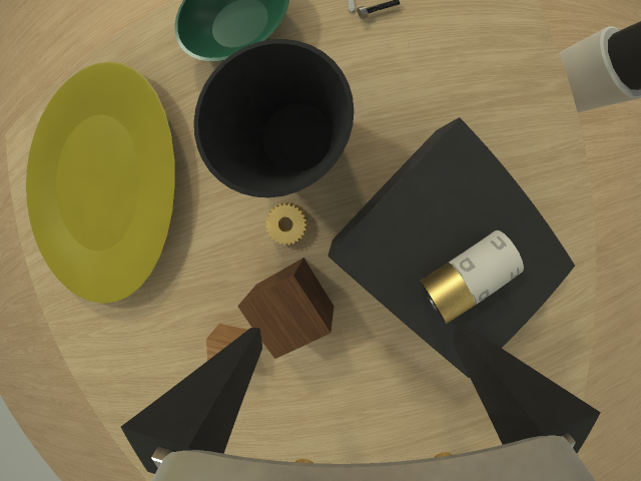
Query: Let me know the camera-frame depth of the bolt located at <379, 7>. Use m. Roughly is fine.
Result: 0.21 m
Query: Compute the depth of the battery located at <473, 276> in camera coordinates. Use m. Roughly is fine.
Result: 0.16 m
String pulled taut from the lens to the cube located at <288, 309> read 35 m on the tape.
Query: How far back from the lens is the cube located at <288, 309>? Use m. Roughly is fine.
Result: 35 m can't be right. It looks like about 0.22 m.
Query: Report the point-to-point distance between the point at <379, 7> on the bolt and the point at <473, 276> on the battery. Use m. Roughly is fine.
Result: 0.23 m
